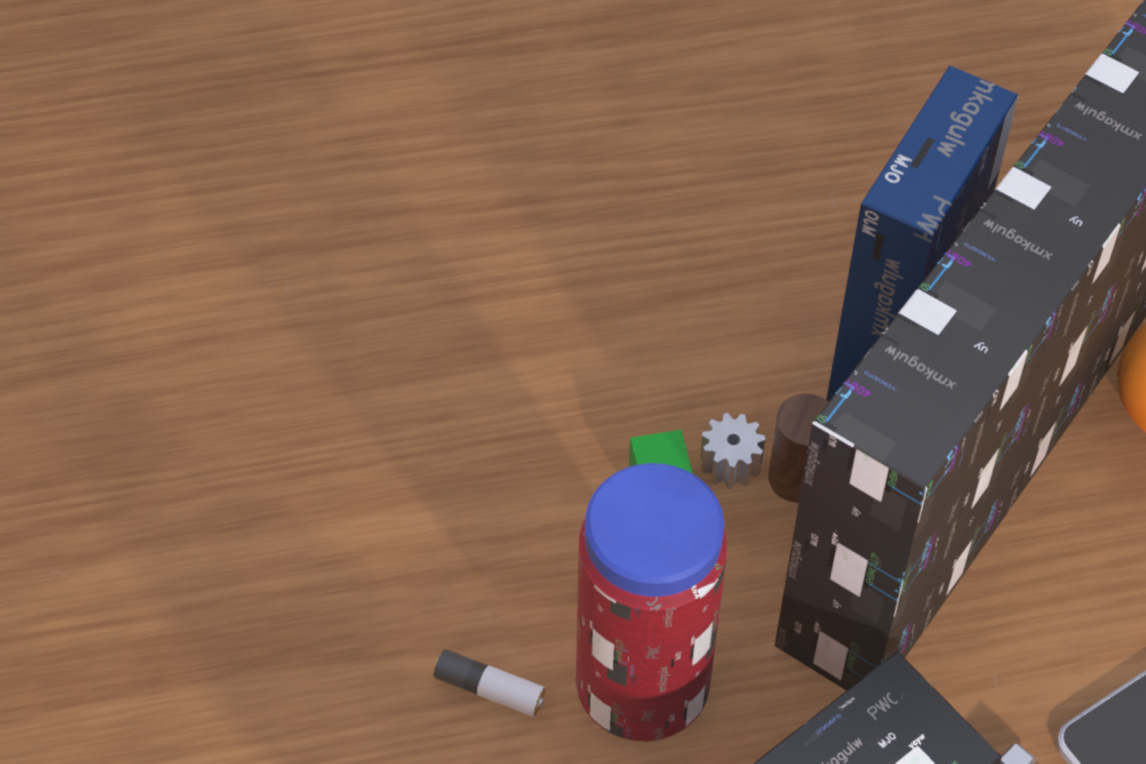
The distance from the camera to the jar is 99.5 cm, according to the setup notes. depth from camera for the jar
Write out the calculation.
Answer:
Depth = 99.5 cm (as stated)
No estimate is needed, so the answer is 99.5 cm.
